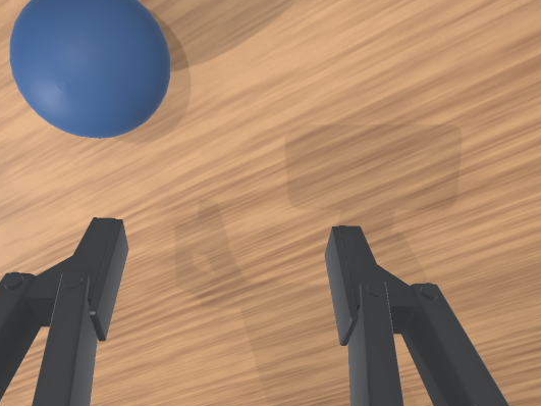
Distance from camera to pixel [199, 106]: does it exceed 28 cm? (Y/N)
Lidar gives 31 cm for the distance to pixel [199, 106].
Y
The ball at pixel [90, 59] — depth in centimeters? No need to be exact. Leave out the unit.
21
